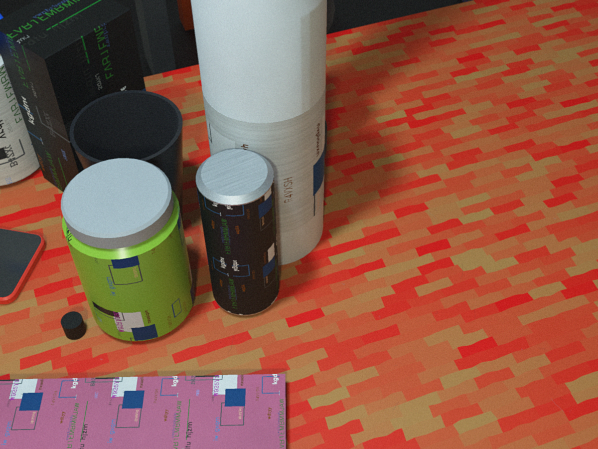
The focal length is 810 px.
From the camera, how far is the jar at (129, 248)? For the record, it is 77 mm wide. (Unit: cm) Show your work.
True size = 7.7 cm (from the question)
Opposite edges: (75, 267), (183, 231)
Apparent size = √((183 − 75)² + (267 − 231)²) = 114 px
Distance from the camera = focal length × true size ÷ apparent size = 810 × 7.7 ÷ 114 = 54.7 cm
